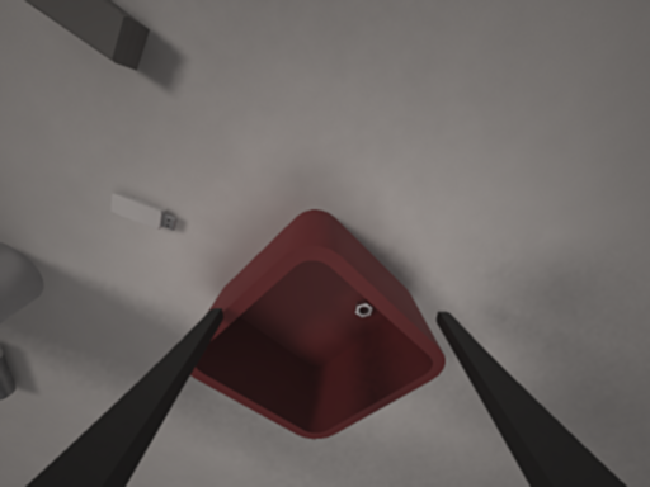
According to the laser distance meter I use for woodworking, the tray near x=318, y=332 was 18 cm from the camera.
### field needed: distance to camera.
18 cm

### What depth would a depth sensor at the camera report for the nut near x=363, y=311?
16.9 cm

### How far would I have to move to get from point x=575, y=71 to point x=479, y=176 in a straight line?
6 cm

